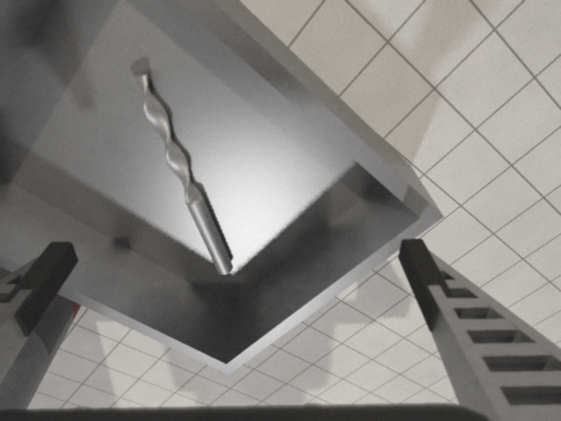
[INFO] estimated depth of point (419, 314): 0.21 meters
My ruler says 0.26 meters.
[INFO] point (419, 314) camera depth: 0.26 meters
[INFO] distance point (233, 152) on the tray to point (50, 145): 0.09 meters
